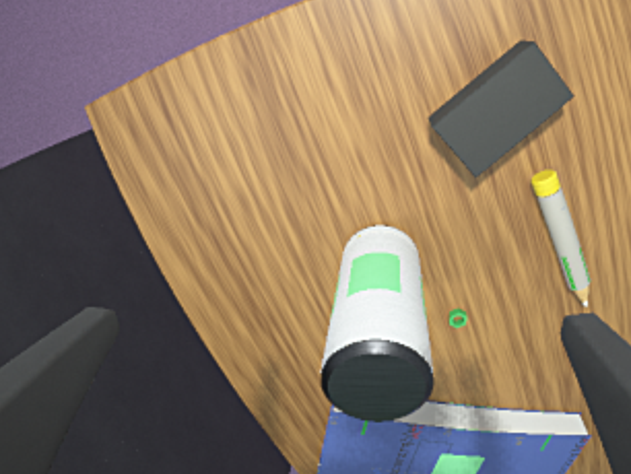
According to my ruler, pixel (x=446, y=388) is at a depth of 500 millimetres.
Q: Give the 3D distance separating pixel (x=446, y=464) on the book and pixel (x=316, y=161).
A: roughly 383 millimetres
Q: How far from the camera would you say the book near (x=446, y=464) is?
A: roughly 501 millimetres
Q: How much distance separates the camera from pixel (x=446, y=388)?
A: 500 millimetres
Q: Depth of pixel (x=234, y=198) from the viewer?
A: roughly 437 millimetres
